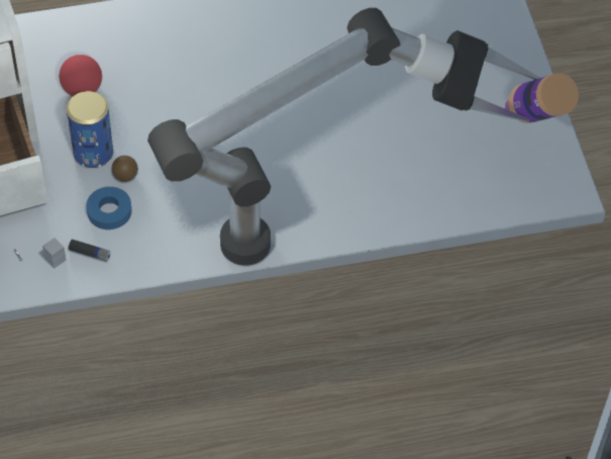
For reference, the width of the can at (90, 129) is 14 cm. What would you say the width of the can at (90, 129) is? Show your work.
Actual size = 14.0 cm (from the question)
So the width is 14.0 cm.
